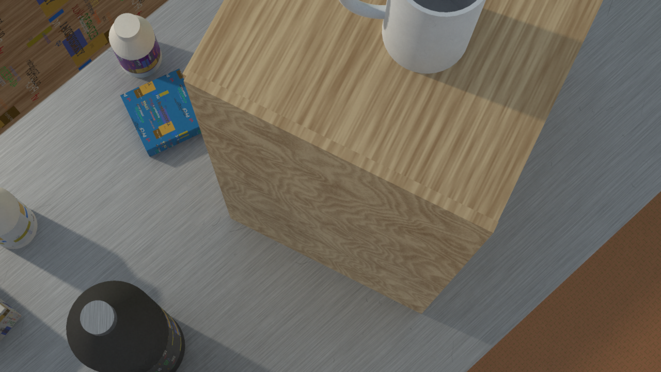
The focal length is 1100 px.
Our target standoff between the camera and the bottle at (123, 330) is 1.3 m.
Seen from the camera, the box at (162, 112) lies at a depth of 1.308 m.
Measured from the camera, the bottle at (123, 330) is 1.001 m away.
